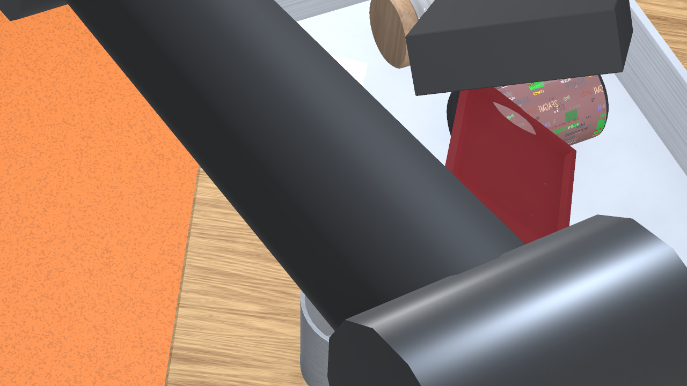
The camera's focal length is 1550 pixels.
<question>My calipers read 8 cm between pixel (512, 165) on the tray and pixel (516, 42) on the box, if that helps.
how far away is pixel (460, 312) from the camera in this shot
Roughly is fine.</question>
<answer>about 37 cm</answer>
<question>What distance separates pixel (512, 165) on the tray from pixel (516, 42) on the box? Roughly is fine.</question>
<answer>8 cm</answer>
